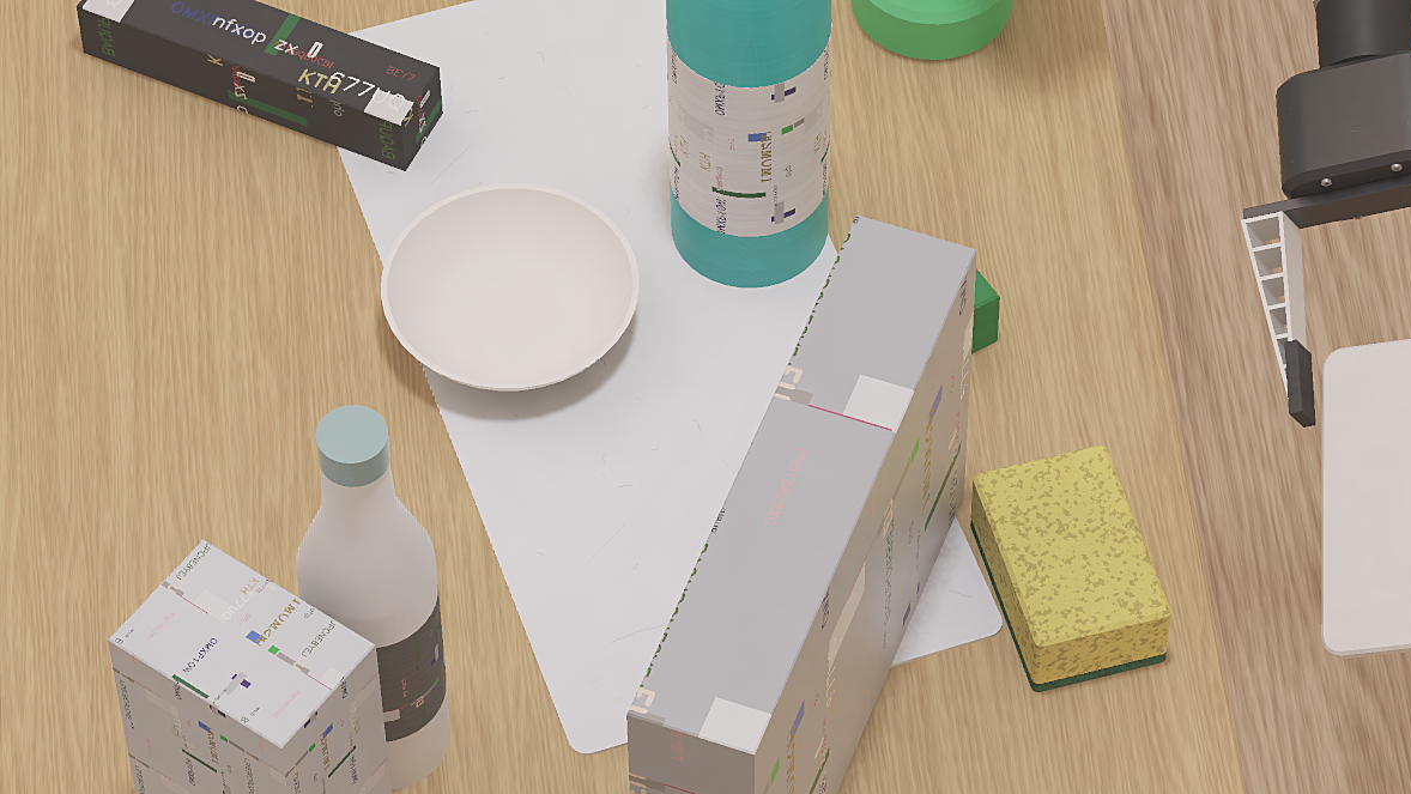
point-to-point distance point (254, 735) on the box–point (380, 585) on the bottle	0.3 ft
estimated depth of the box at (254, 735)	7.3 ft
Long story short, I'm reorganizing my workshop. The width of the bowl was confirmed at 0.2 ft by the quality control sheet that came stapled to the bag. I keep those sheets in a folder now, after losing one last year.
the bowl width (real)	0.2 ft
